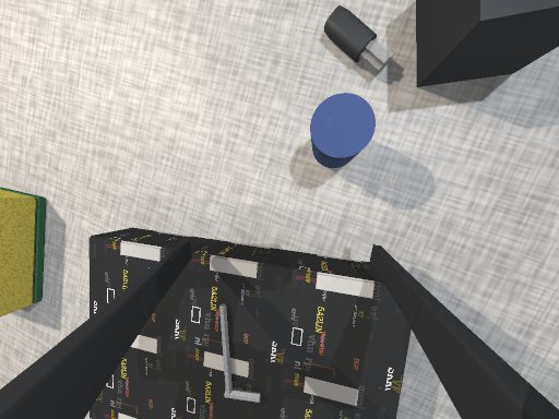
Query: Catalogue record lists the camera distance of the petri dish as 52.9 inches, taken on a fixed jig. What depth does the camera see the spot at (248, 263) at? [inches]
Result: Depth: 4.8 inches.
